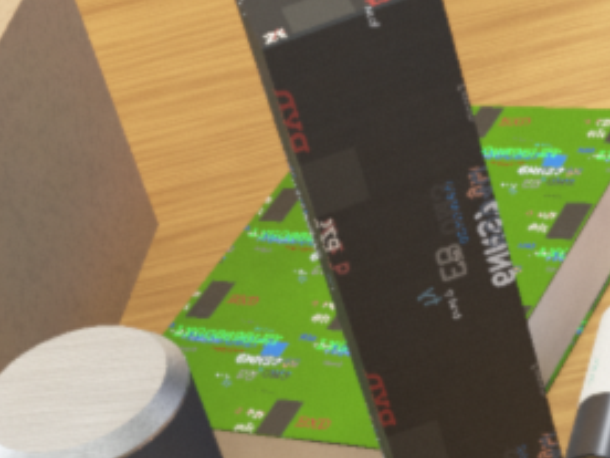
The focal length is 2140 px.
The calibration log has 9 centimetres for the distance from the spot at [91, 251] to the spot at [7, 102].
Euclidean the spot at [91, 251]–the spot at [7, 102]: 9 centimetres
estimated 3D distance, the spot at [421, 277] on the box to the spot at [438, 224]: 2 centimetres
